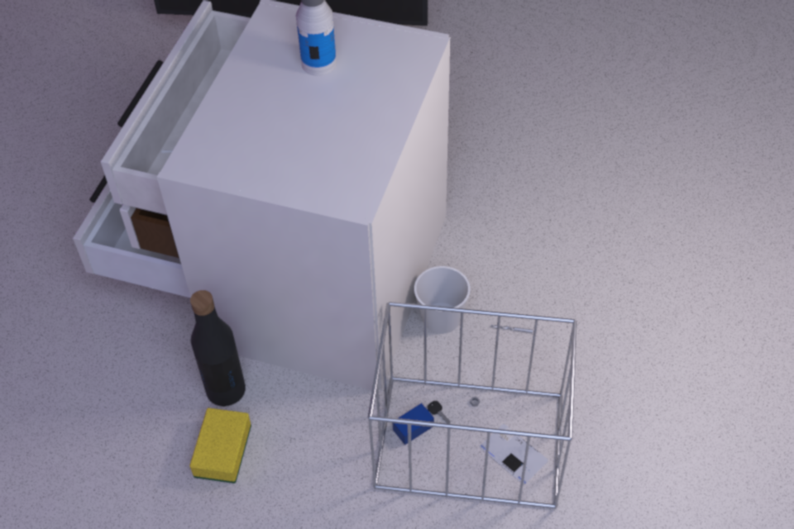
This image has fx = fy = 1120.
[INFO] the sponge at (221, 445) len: 10cm.
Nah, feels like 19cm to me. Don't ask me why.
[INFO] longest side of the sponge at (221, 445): 10cm.
